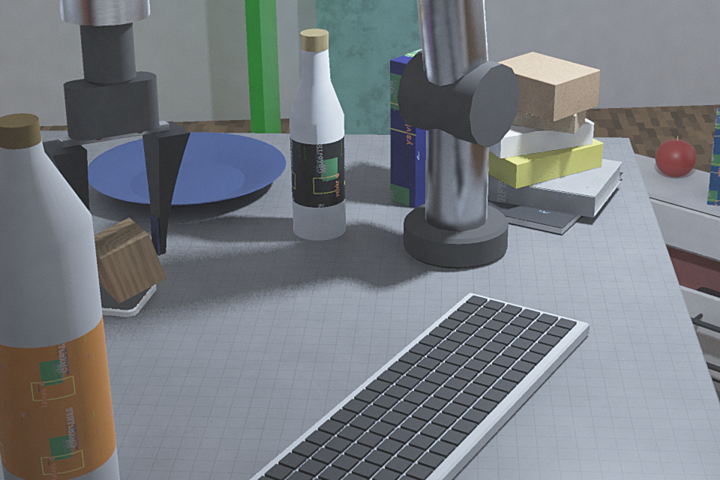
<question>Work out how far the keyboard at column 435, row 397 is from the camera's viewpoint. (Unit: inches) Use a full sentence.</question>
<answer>The depth of the keyboard at column 435, row 397 is 44.3 inches.</answer>
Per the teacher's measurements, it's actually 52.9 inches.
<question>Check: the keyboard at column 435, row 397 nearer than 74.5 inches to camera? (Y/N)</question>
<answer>Y</answer>
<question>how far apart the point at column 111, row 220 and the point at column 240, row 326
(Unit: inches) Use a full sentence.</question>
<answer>The point at column 111, row 220 and the point at column 240, row 326 are 14.8 inches apart.</answer>
